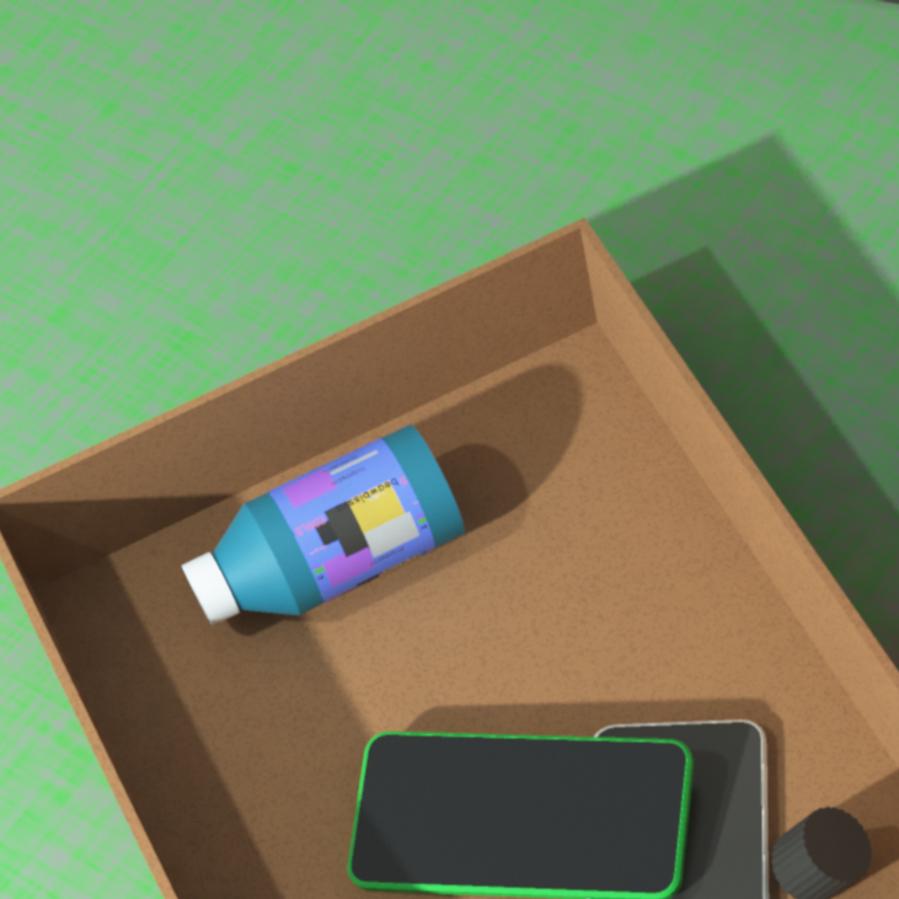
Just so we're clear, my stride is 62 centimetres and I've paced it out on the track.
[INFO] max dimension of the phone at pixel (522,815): 14 centimetres.
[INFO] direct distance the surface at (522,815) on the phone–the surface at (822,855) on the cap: 13 centimetres.
